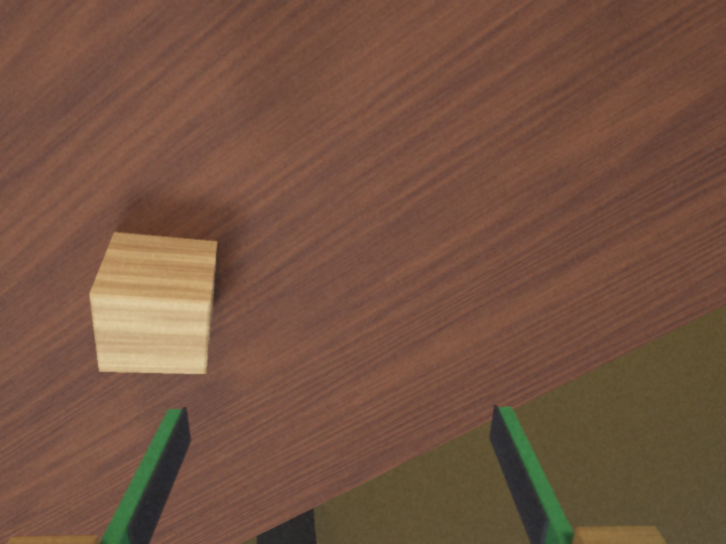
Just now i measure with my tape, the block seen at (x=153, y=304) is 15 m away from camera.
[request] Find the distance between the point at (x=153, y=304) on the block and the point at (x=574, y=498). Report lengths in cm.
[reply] 220.2 centimeters.
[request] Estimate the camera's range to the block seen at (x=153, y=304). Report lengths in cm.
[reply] About 15.3 centimeters, going by the photo. Is 15 m a typo?
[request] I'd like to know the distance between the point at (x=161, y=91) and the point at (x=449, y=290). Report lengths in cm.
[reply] 13.5 centimeters.
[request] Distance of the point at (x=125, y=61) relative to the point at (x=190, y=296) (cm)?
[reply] 7 centimeters.
